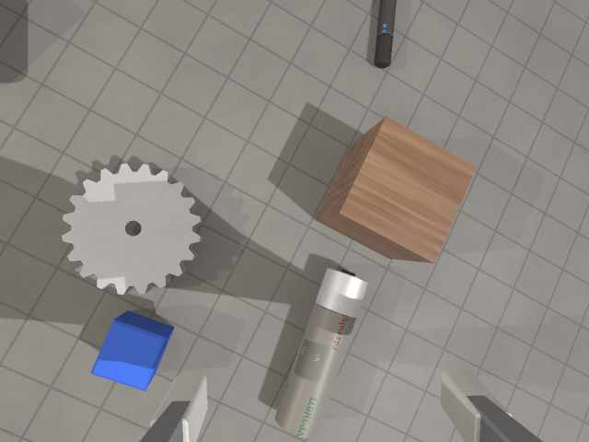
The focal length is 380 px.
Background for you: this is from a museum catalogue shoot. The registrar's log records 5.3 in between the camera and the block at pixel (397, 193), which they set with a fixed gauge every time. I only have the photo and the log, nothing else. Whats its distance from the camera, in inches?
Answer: 5.3
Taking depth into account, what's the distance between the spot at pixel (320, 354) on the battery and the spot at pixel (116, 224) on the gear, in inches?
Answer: 3.7
